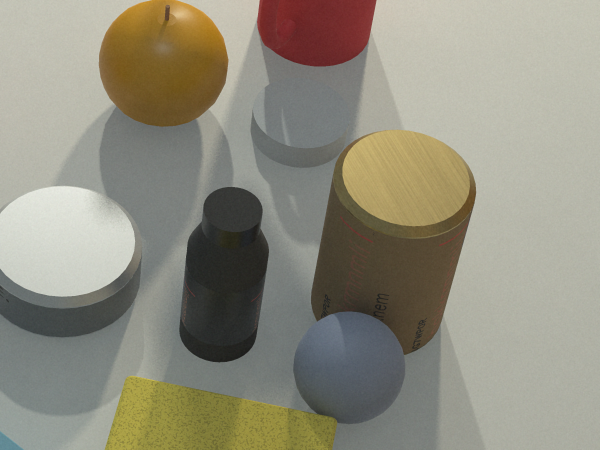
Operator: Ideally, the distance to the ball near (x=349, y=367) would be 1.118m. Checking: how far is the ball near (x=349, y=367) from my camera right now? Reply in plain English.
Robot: The z-distance from the camera to the ball near (x=349, y=367) is 0.904m.
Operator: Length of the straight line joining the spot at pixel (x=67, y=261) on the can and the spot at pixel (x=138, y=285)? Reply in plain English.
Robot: As the crow flies, the spot at pixel (x=67, y=261) on the can to the spot at pixel (x=138, y=285) is 0.046m.
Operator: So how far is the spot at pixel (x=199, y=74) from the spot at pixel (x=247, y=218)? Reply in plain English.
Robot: Measured point to point, the spot at pixel (x=199, y=74) and the spot at pixel (x=247, y=218) are 0.158m apart.
